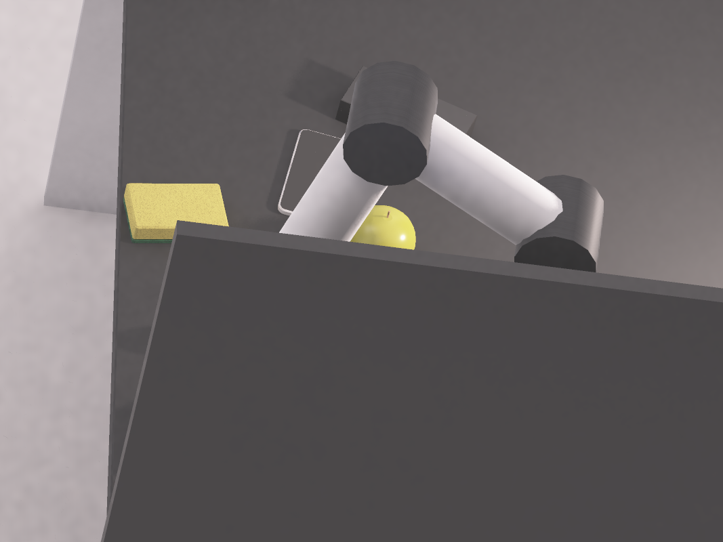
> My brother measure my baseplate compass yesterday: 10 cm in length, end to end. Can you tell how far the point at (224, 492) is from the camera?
Depth: 408 cm.
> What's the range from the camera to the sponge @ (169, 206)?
The camera is 451 cm from the sponge @ (169, 206).
